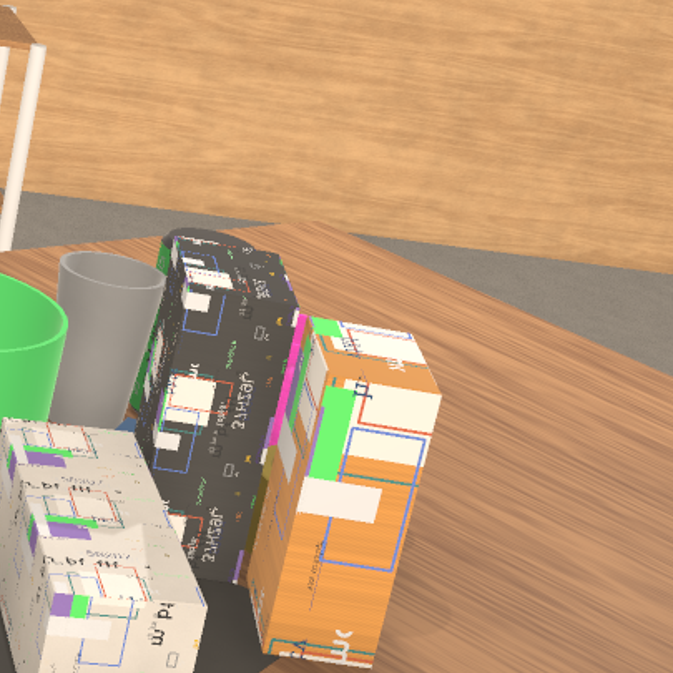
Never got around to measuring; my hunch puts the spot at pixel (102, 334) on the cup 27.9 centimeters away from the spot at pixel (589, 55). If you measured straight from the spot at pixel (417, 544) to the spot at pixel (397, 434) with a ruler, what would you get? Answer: About 24.1 centimeters
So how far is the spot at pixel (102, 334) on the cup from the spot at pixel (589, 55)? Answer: About 390.9 centimeters
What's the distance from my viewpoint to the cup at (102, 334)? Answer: About 140 centimeters
